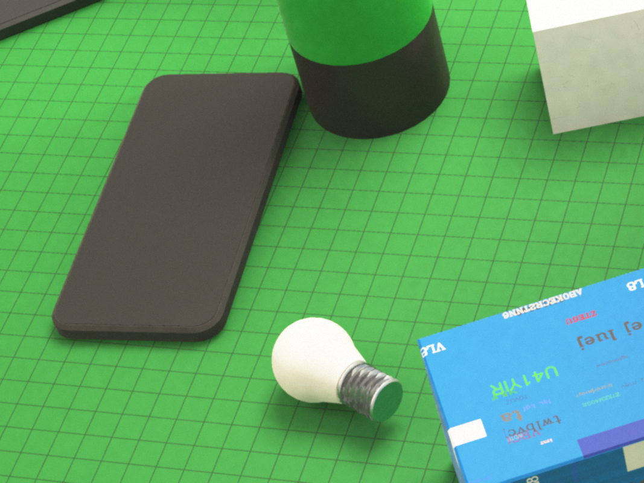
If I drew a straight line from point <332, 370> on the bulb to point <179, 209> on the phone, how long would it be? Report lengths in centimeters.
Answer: 13 centimeters
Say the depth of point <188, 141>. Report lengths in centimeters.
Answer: 86.2 centimeters
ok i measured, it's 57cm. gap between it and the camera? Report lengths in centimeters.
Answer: 57 centimeters
